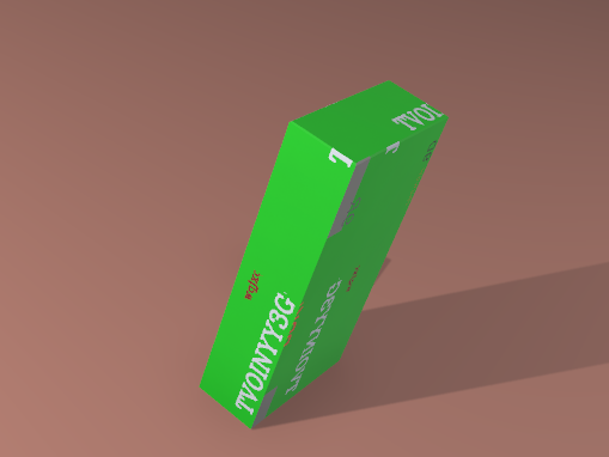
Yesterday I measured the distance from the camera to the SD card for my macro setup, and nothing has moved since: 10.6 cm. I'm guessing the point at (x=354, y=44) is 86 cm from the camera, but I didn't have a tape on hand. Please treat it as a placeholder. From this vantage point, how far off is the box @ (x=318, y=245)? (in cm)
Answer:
about 47.2 cm
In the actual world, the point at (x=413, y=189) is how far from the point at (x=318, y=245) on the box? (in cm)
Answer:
about 8.5 cm
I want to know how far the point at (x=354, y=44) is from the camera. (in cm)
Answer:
about 99.5 cm
